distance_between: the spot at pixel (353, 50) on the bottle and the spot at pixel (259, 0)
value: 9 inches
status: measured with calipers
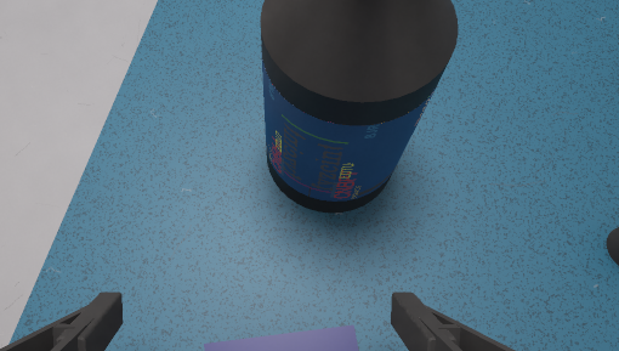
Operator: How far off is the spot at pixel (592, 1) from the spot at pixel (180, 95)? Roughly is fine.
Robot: 13 inches
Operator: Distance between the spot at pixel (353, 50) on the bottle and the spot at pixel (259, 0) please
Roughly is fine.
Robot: 9 inches
